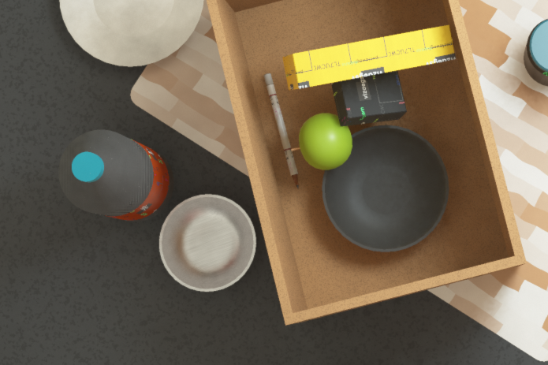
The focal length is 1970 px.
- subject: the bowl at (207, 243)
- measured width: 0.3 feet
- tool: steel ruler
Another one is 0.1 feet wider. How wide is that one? 0.4 feet.
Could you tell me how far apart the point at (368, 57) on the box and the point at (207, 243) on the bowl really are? ~0.9 feet.
